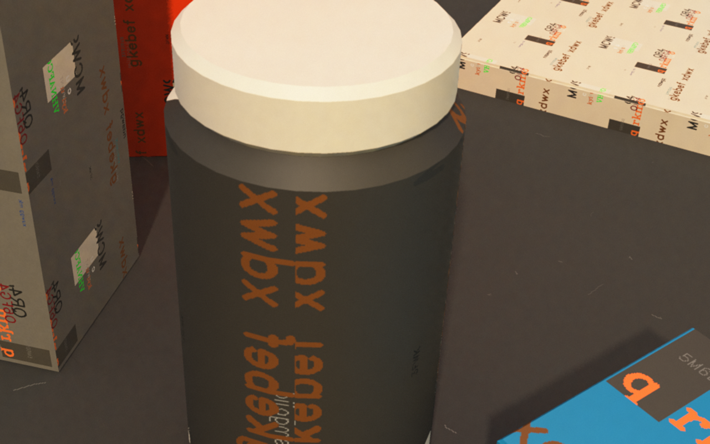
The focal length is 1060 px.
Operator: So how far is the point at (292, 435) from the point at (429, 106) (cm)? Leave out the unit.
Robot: 8.4
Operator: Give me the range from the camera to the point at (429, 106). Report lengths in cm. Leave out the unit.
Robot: 20.6
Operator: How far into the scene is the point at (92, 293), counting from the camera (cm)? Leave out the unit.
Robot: 33.5
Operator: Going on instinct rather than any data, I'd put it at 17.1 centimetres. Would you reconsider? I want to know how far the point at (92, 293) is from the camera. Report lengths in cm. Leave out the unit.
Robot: 33.5
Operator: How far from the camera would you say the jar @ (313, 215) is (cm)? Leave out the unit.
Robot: 20.5
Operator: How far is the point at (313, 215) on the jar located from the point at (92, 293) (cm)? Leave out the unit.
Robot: 15.2
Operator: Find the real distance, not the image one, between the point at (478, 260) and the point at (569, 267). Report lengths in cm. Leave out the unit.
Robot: 3.2
